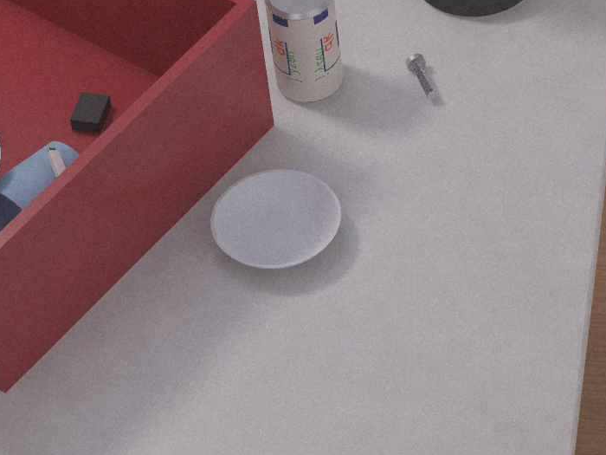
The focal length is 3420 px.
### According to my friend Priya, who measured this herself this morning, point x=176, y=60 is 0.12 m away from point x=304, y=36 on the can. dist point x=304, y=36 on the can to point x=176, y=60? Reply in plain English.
Using the given value, 0.12 m.

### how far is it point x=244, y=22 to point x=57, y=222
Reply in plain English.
I get 0.23 m.

